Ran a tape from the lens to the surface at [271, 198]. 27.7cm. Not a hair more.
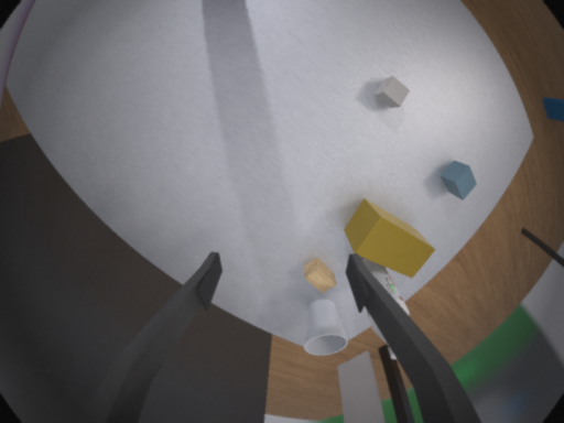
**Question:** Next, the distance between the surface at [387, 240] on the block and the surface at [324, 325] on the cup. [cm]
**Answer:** 16.6cm.

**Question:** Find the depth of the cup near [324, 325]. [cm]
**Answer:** 28.6cm.

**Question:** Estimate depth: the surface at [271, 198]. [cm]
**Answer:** 27.7cm.

